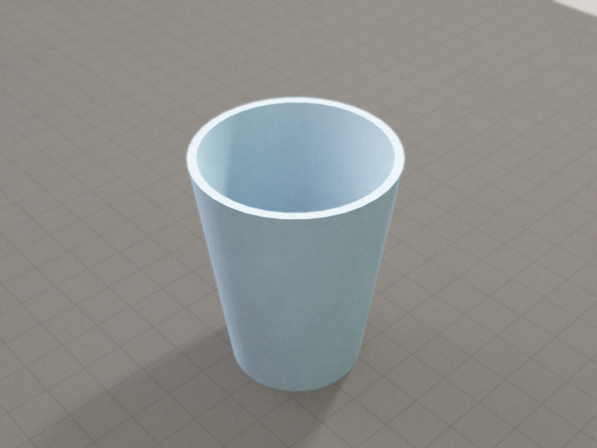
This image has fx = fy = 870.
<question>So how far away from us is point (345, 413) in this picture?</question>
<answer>0.326 m</answer>
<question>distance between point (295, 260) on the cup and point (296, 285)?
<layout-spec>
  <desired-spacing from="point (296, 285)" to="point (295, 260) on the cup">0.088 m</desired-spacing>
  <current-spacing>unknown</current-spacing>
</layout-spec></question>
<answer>0.012 m</answer>
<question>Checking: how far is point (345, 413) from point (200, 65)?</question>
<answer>0.282 m</answer>
